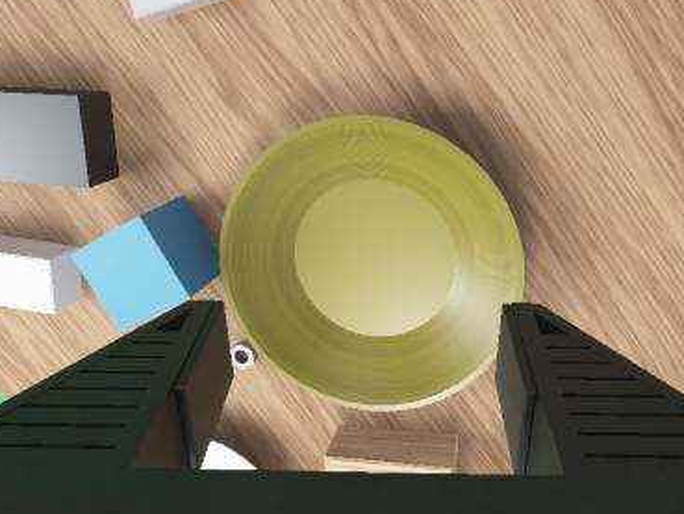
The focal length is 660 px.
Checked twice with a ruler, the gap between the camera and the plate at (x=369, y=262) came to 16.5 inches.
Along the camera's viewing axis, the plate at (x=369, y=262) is 16.5 inches out.
